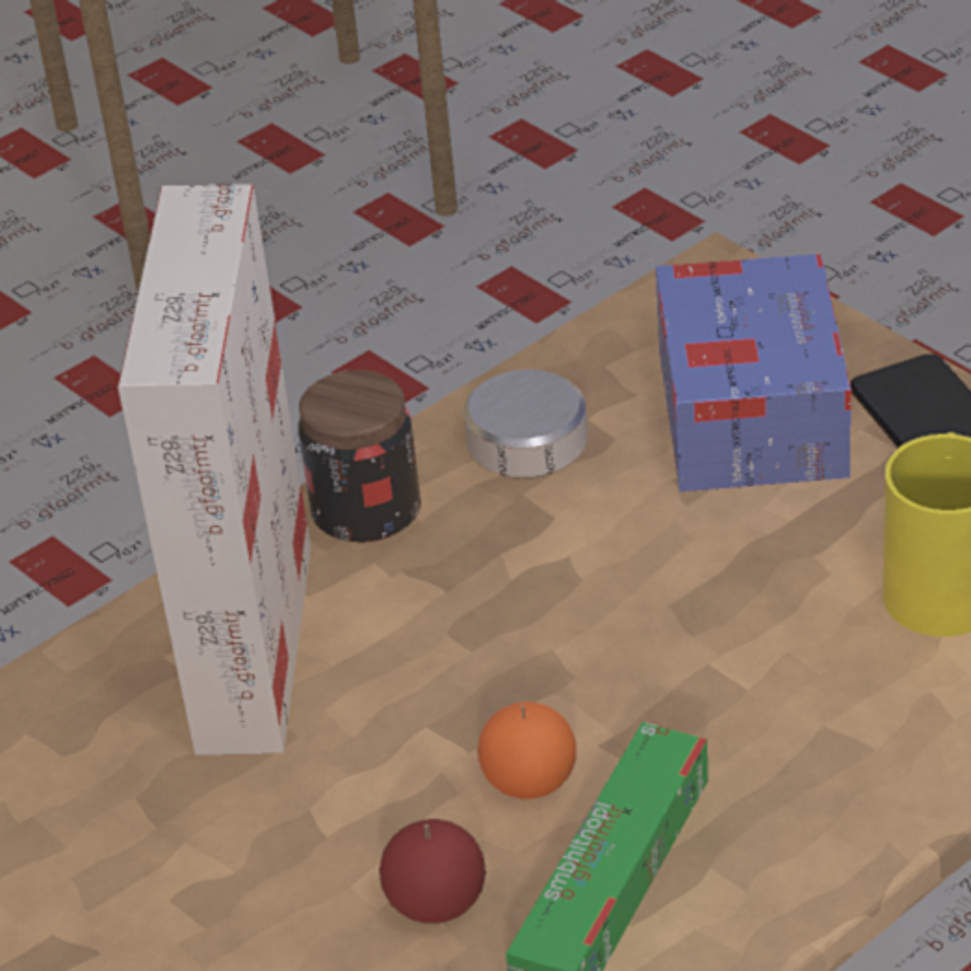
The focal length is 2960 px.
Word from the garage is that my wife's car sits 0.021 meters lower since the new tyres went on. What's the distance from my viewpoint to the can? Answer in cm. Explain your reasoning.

Actual size ≈ 8.3 cm
Edges: (465, 424), (585, 424)
Apparent size = 585 - 465 = 120 px
Distance = focal length * actual size / apparent size = 2960 * 8.3 / 120 = 204.7 cm
